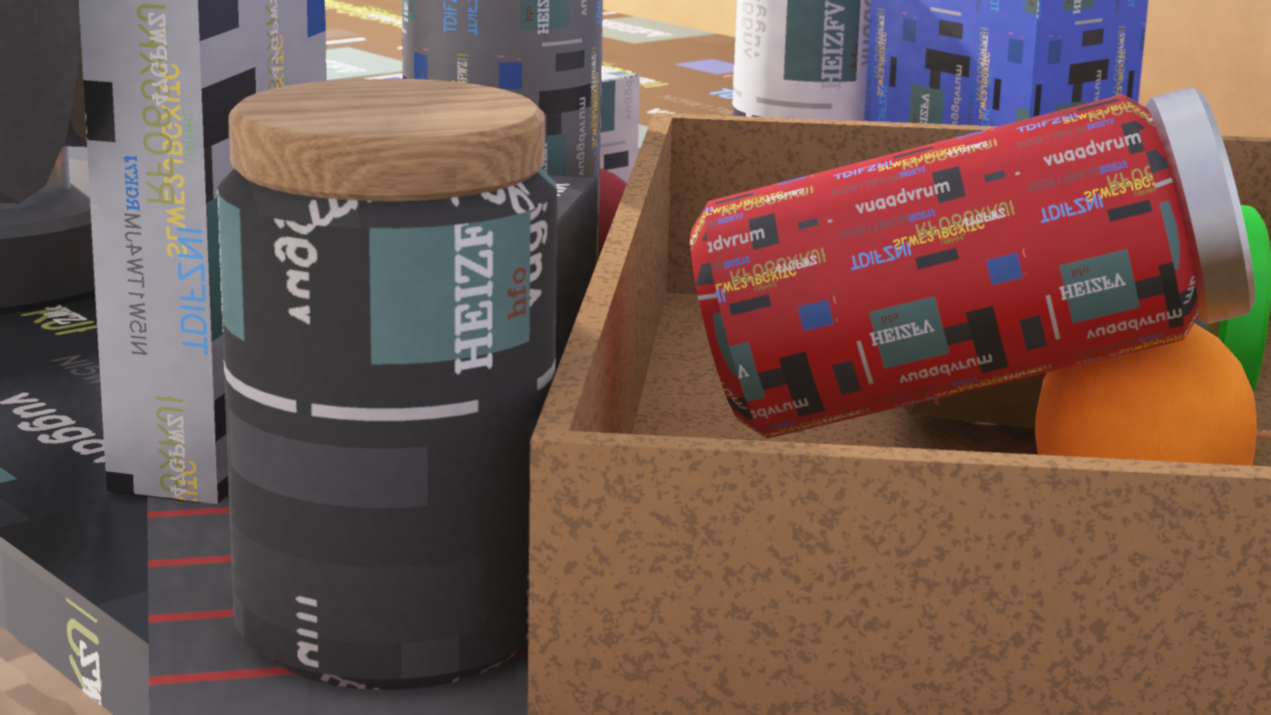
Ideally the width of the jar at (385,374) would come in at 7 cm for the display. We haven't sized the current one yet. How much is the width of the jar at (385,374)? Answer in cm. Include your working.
Distance ≈ 52.1 cm
Edge pixels: (225, 384), (551, 384)
Size in pixels = 551 - 225 = 326 px
Focal length ≈ 2120 px
Actual size = distance * size in pixels / focal length = 52.1 * 326 / 2120 = 8.0 cm
